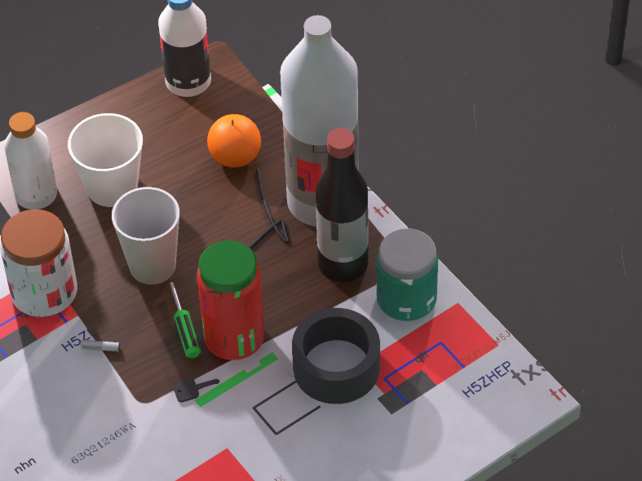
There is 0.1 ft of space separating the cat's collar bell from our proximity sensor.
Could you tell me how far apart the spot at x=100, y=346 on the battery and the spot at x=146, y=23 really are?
It comes to 4.2 ft.
